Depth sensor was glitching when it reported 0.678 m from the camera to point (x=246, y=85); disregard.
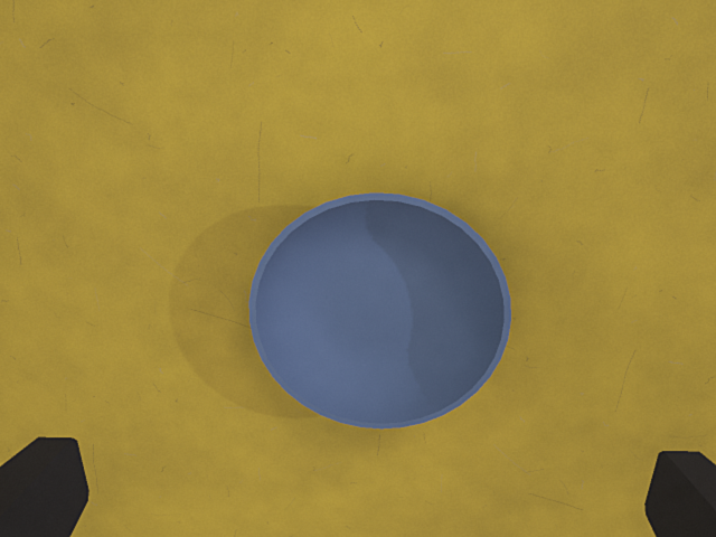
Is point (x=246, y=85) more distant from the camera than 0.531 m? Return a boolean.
false
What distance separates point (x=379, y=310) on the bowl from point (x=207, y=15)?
Roughly 0.148 m.
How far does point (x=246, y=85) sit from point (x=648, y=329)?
Just about 0.217 m.
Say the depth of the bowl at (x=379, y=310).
Looks like 0.269 m.
